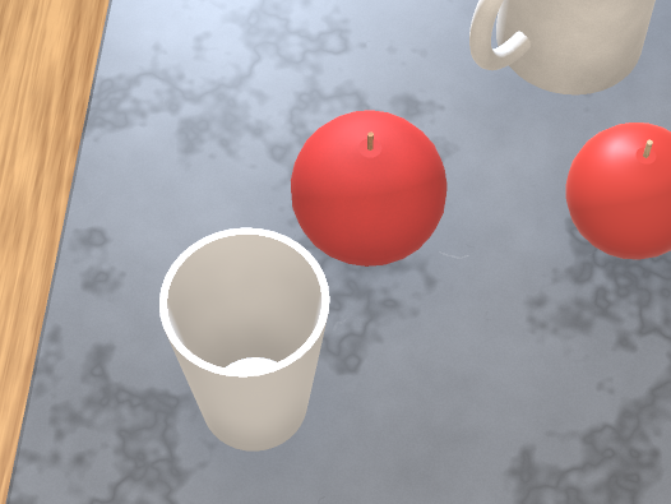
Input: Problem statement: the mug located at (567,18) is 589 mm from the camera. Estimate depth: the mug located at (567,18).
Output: The mug located at (567,18) sits 589 mm from the camera.
